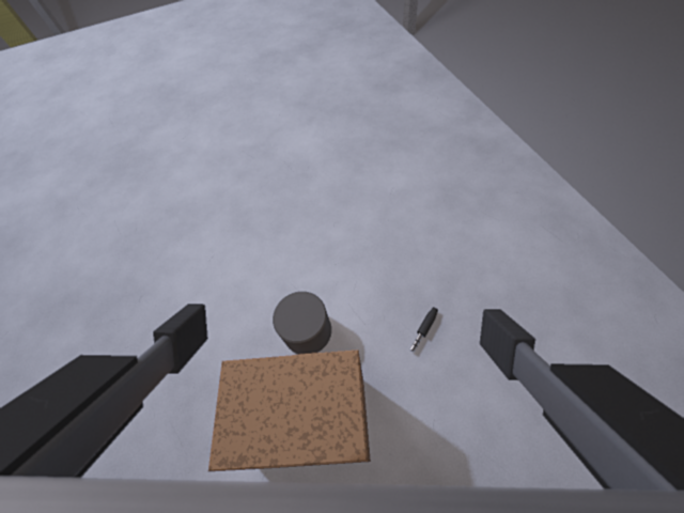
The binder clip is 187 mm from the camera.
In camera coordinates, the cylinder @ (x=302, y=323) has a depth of 221 mm.
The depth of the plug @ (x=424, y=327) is 238 mm.
